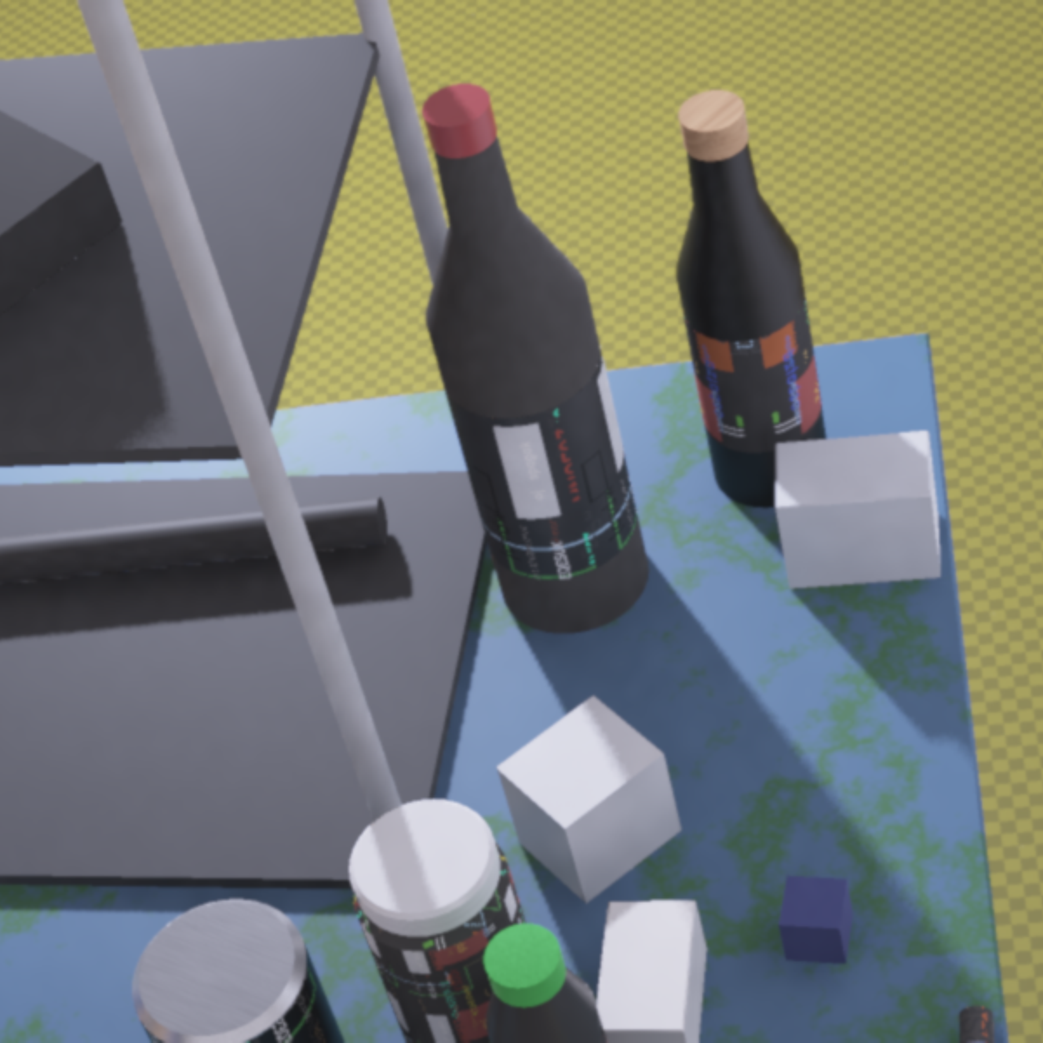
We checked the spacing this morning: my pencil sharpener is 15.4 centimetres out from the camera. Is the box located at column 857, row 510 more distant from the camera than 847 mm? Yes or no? Yes
